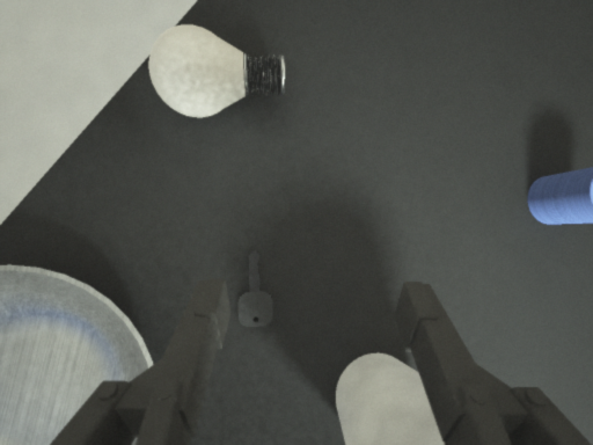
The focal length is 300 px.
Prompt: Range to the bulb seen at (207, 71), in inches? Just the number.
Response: 6.8

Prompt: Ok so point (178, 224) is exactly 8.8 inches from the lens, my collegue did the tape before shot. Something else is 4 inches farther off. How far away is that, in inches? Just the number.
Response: 12.8

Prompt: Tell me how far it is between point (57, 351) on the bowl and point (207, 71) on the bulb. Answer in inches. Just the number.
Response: 8.4

